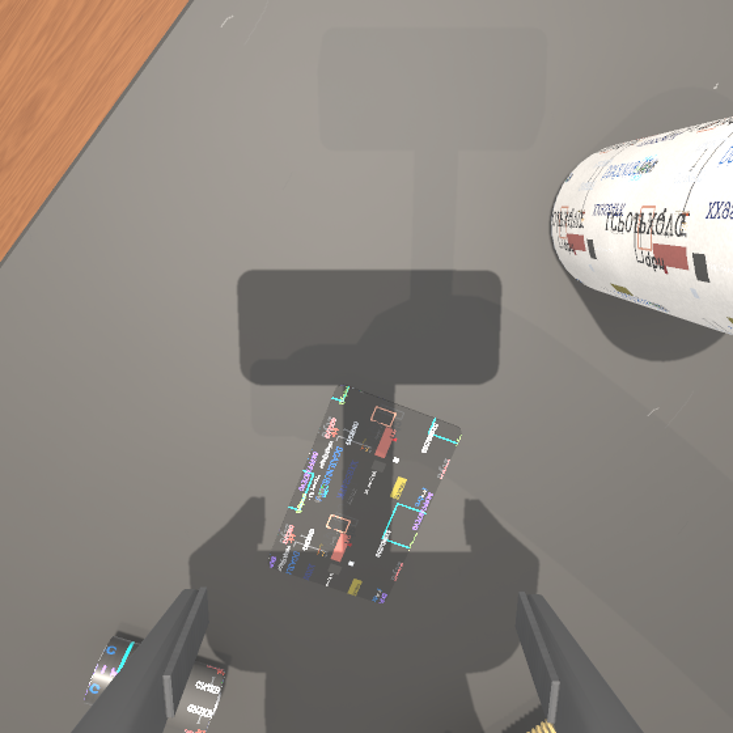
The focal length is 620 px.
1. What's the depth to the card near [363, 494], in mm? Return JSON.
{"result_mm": 253}
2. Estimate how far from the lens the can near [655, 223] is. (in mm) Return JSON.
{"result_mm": 148}
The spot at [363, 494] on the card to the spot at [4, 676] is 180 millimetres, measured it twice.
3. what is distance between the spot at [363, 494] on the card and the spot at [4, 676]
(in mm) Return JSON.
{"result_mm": 180}
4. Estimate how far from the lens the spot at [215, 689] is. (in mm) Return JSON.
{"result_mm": 255}
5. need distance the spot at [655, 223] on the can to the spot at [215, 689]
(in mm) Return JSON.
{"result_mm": 238}
